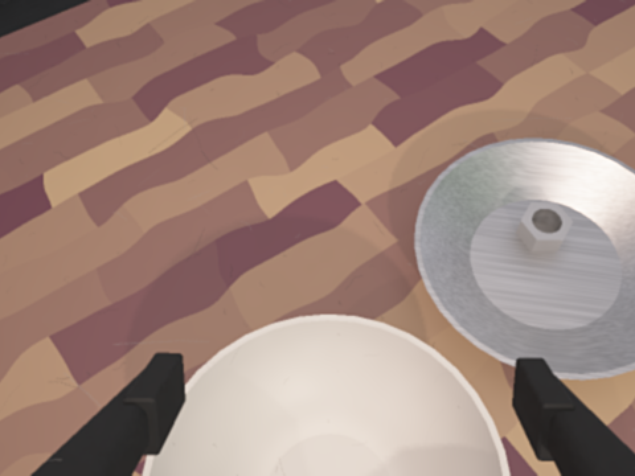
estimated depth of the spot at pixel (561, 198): 14.6in
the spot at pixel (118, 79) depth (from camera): 17.7in
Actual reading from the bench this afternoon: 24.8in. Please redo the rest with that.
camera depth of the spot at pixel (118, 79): 24.8in
